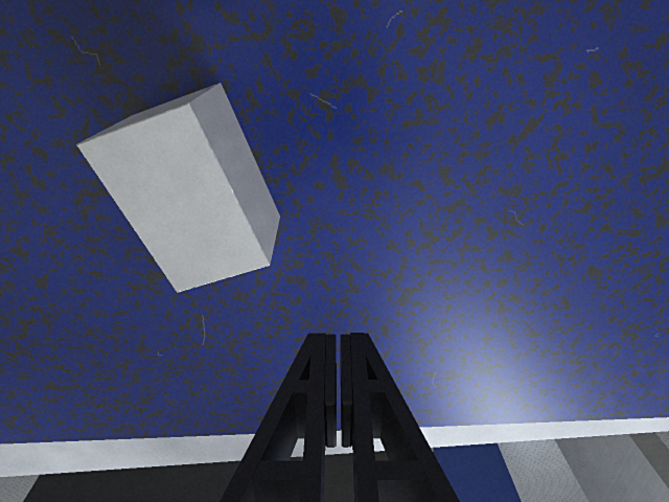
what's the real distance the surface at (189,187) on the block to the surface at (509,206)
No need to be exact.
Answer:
12 centimeters
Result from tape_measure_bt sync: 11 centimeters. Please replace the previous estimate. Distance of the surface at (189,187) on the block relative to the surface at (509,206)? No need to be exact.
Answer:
11 centimeters
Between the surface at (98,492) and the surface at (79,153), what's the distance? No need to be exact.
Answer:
129 centimeters
